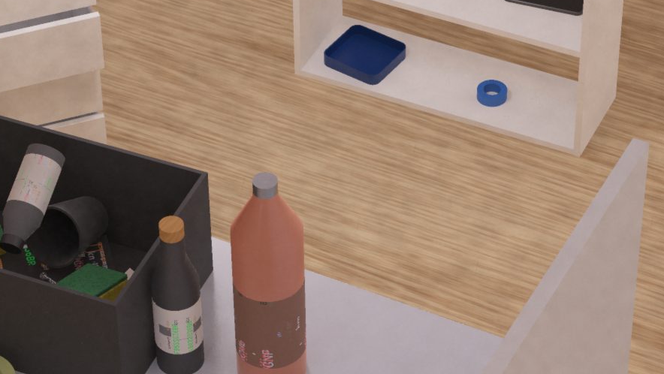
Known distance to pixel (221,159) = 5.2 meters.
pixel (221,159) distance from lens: 5.2 meters.
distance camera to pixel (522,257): 4.98 meters.
